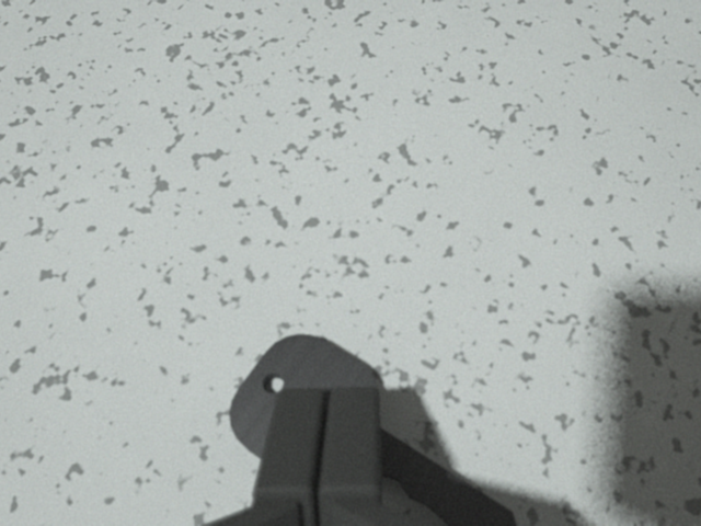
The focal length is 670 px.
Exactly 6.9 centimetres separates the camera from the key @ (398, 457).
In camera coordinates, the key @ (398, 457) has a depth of 6.9 centimetres.
